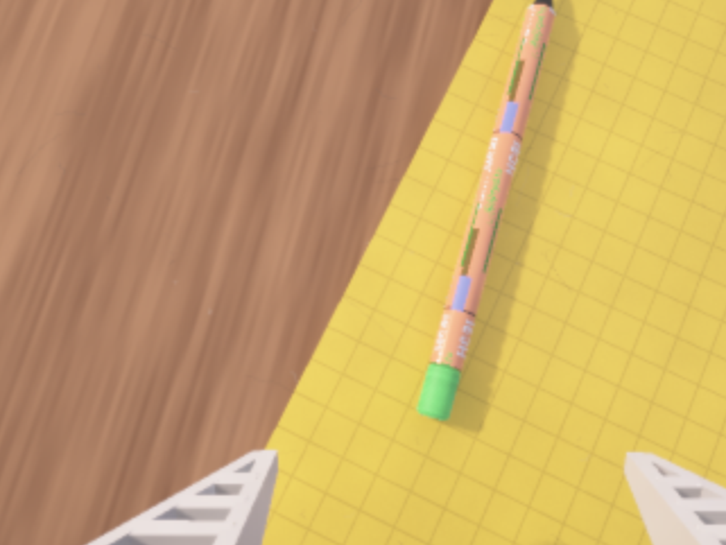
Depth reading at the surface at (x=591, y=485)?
17.6 cm
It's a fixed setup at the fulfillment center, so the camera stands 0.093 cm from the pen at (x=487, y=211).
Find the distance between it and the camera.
Roughly 18.7 cm. The 0.093 cm figure must have the wrong number or unit.
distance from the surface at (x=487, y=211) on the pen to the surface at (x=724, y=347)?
8.2 cm
